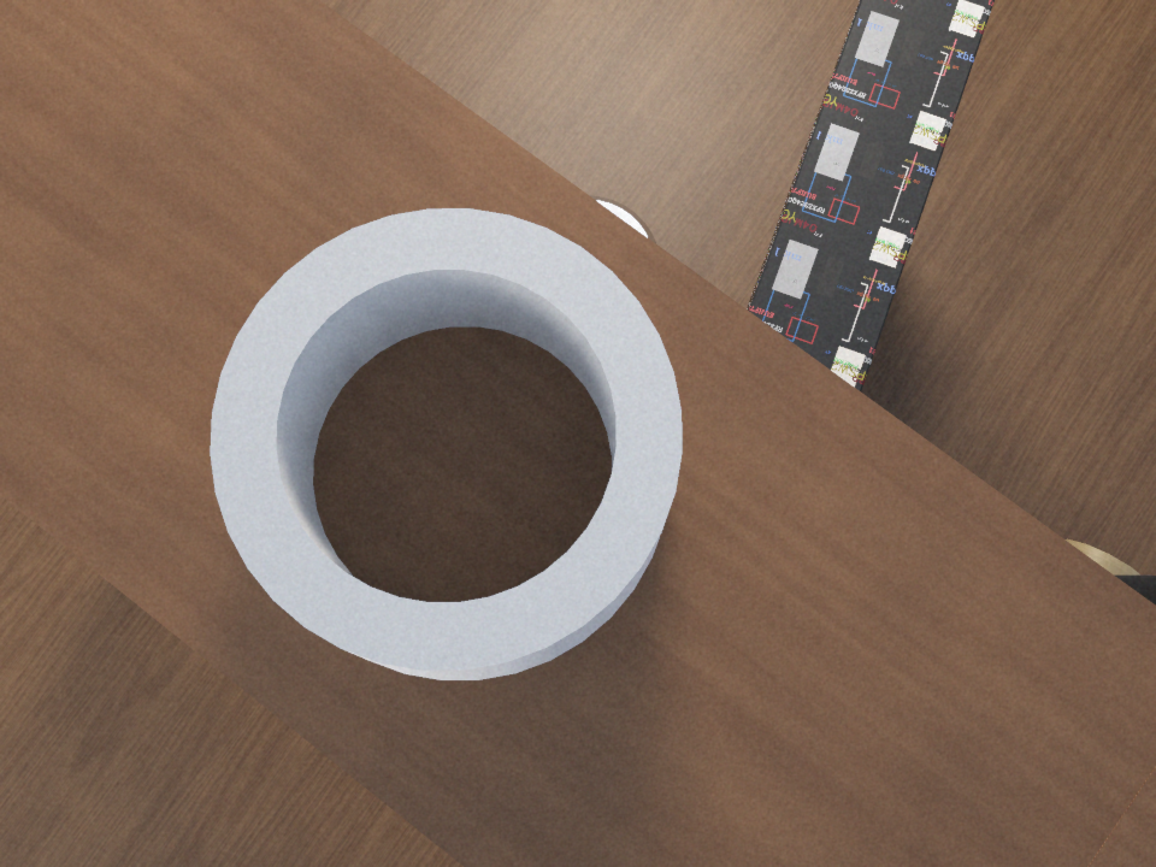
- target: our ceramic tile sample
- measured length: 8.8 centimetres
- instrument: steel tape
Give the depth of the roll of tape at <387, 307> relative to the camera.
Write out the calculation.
True span ~ 10.5 cm
Edge pixels: (226, 359), (664, 520)
Span in pixels = sqrt((664 - 226)**2 + (520 - 359)**2) = 467 px
Focal length ~ 1540 px
Depth = focal length * true span / span in pixels = 1540 * 10.5 / 467 = 34.6 cm
